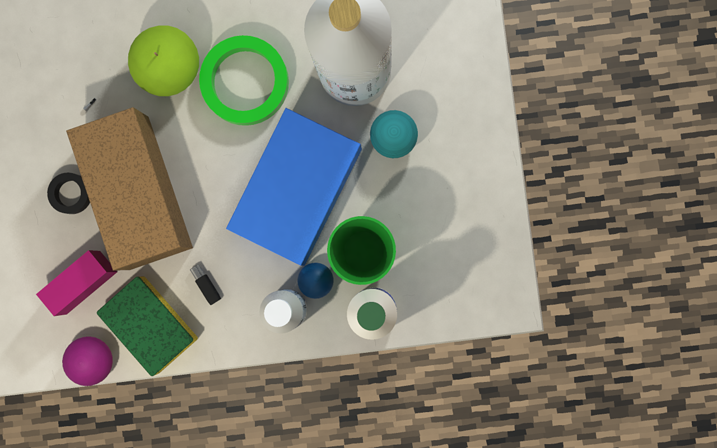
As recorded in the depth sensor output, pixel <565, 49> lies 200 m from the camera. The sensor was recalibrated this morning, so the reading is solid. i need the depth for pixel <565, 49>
That 200 m doesn't fit this picture. I'd estimate 198 cm.
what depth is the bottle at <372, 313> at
about 119 cm
